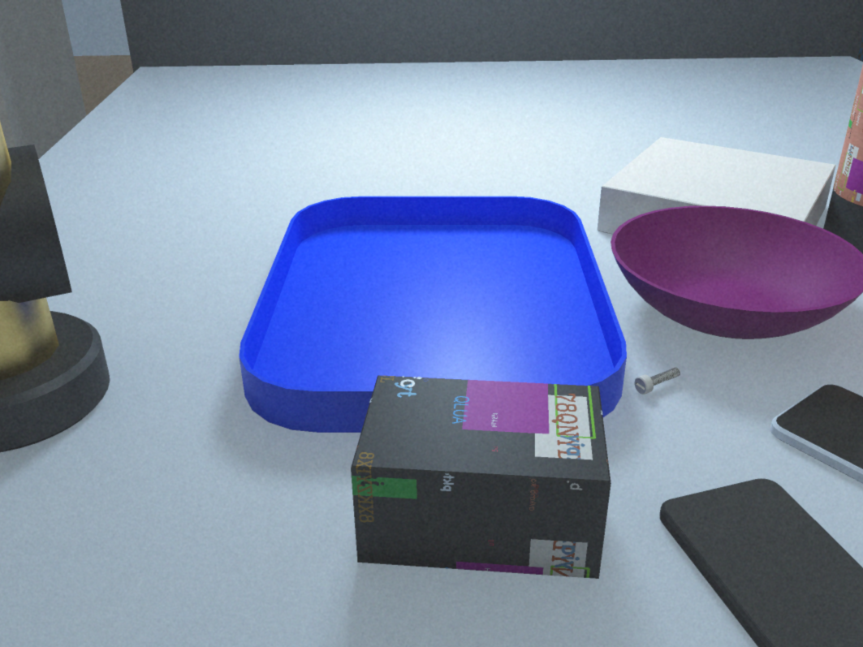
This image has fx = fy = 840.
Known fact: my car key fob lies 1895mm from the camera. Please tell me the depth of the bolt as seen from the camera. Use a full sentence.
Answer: Seen from the camera, the bolt lies at a depth of 514mm.
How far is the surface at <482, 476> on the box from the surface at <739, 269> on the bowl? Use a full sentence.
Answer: A string stretched from the surface at <482, 476> on the box to the surface at <739, 269> on the bowl would measure 374mm.
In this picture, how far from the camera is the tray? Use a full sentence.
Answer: The depth of the tray is 615mm.
